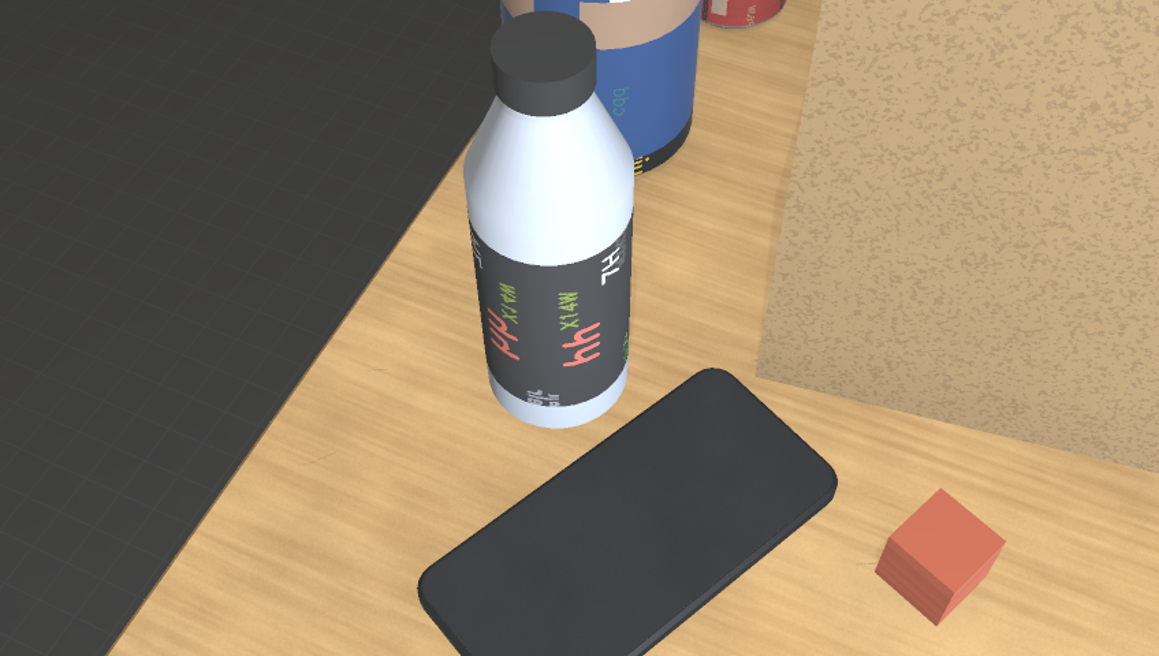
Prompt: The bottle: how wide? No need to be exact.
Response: It's about 5 centimetres across.

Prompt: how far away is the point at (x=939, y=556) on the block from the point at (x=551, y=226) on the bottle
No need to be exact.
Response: I'd say 17 centimetres.

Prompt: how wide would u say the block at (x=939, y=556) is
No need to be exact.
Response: Something like 3 centimetres.

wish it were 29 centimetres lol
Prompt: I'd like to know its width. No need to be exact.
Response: Close to 3 centimetres.

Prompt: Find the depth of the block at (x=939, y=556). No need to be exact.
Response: Estimated at 41 centimetres.

